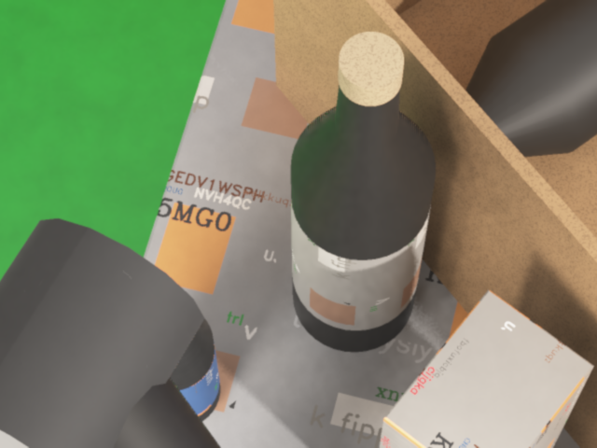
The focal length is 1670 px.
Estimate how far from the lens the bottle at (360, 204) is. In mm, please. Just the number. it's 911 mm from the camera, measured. 911
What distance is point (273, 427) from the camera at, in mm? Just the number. 1090
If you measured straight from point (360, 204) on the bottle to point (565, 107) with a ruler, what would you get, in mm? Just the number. 235
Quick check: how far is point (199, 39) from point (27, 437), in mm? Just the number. 1700
